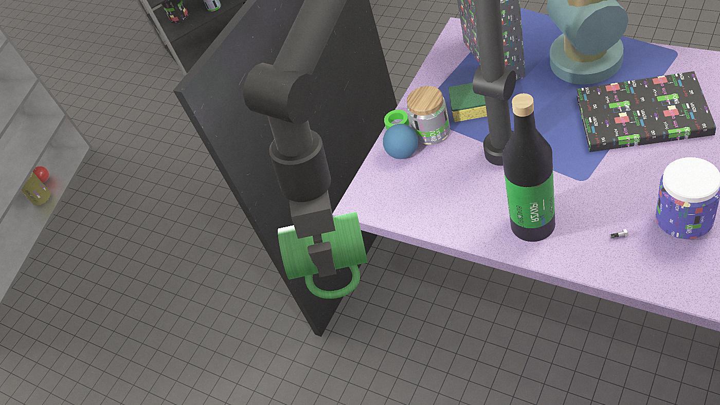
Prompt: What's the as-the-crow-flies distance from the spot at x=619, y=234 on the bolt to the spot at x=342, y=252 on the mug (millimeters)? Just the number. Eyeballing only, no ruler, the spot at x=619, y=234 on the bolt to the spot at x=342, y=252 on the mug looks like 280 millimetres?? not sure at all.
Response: 549

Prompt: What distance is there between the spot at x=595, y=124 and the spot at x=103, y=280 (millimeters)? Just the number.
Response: 1570

